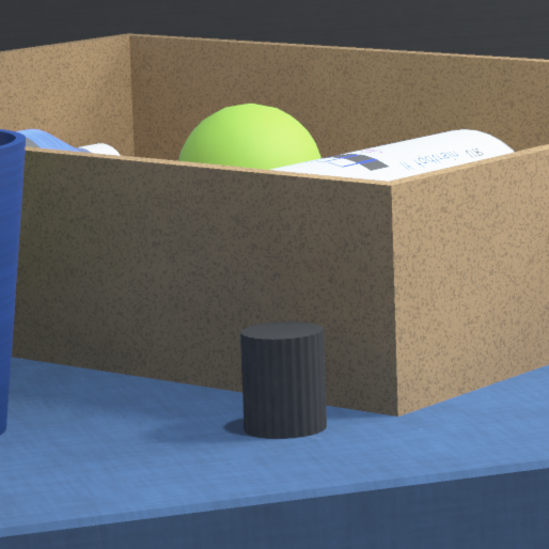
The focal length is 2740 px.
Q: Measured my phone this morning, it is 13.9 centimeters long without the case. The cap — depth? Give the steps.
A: Physical size ≈ 2.5 cm
Edge pixels: (242, 381), (325, 378)
Size in pixels = √((325 - 242)² + (381 - 378)²) = 83 px
Distance = focal length × physical size / size in pixels = 2740 × 2.5 / 83 = 82.5 cm
